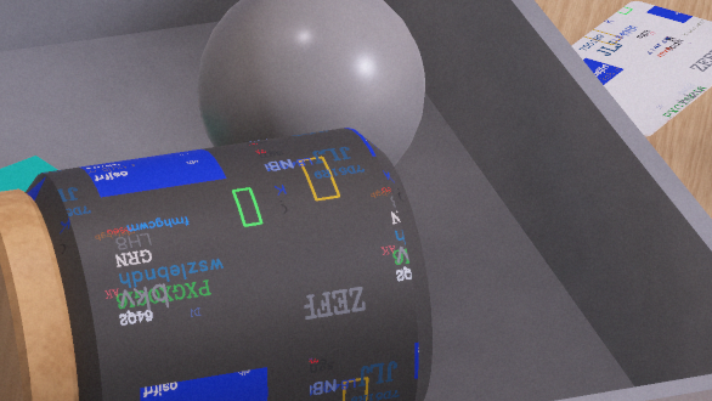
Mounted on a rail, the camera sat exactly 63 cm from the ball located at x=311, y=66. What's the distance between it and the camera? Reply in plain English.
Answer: The range from the camera to the ball located at x=311, y=66 is 63 cm.
